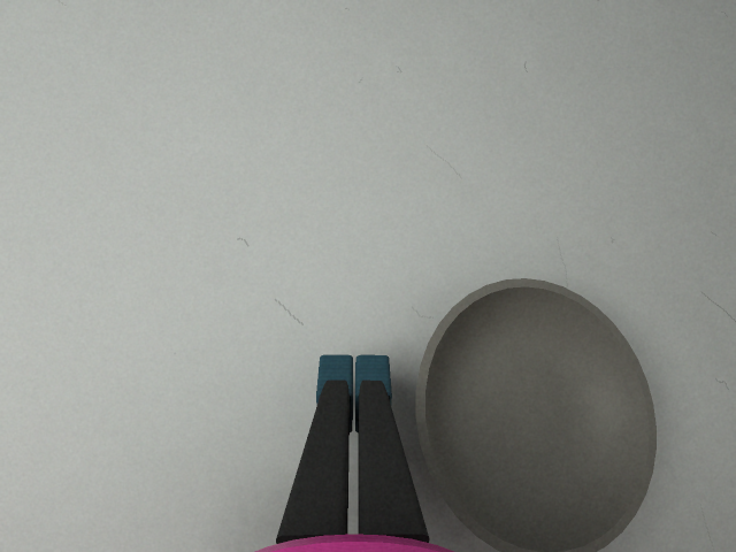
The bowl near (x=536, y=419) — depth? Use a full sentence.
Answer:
Along the camera's viewing axis, the bowl near (x=536, y=419) is 16.4 cm out.
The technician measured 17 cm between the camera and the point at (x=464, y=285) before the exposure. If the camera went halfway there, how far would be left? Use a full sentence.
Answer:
That would be 8.5 cm.
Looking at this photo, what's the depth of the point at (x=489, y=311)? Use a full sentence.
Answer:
Along the camera's viewing axis, the point at (x=489, y=311) is 15.7 cm out.
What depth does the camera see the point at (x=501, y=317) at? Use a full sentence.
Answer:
In camera coordinates, the point at (x=501, y=317) has a depth of 16.1 cm.
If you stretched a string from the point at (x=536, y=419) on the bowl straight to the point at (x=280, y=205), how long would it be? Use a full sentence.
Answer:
Between the point at (x=536, y=419) on the bowl and the point at (x=280, y=205), the distance is 11.4 cm.
